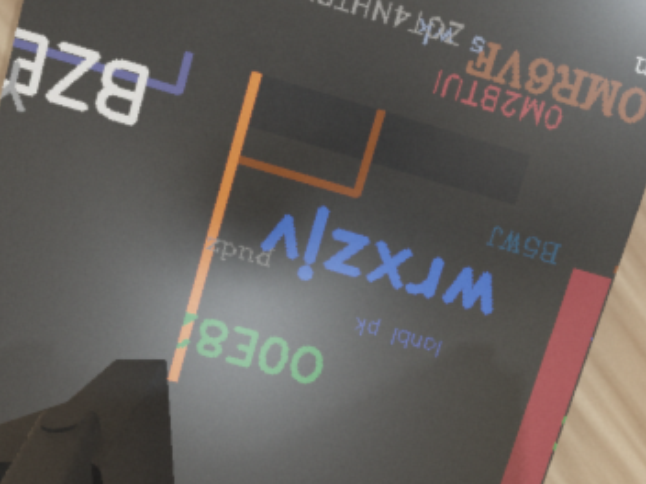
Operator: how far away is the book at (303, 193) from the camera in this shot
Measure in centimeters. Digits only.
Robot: 17.7
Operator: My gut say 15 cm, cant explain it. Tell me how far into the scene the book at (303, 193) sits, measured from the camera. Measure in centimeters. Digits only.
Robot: 17.7
